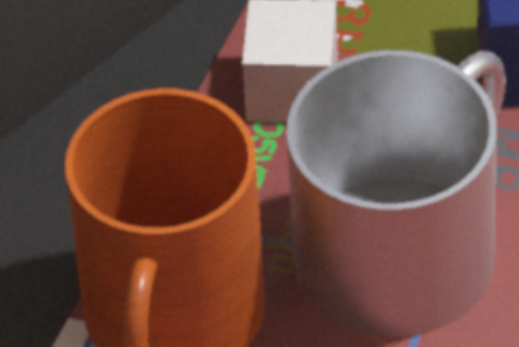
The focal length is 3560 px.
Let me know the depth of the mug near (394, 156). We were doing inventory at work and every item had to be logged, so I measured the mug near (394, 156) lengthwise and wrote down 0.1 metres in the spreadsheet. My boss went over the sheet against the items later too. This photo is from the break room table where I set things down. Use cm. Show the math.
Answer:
True span = 10.0 cm (given)
Opposite edges: (396, 51), (396, 335)
Span in the image = 335 - 51 = 284 px
Distance = focal length * true span / span in the image = 3560 * 10.0 / 284 = 125.4 cm
